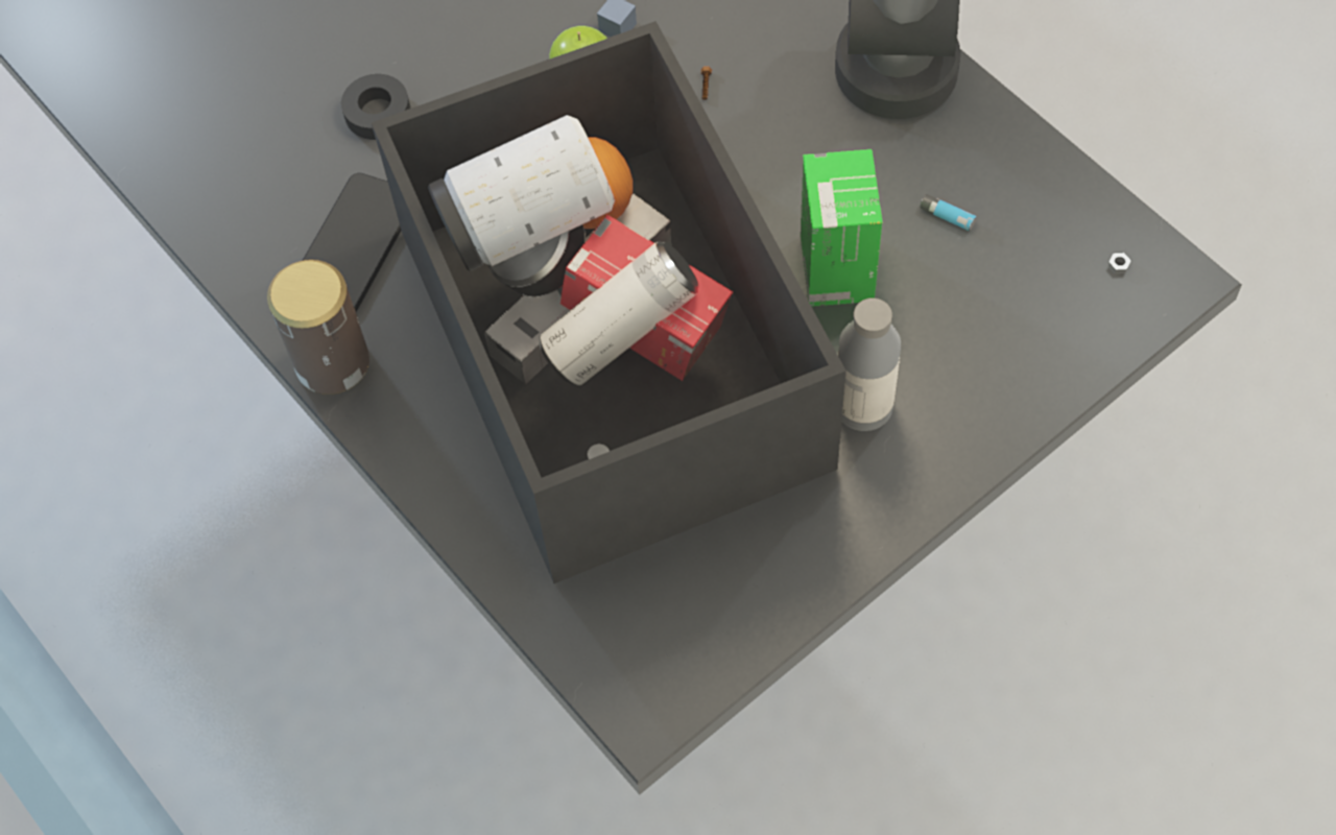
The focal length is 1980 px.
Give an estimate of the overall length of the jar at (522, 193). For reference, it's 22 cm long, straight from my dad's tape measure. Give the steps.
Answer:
True size = 22.0 cm (your figure)
So the length is 22.0 cm.
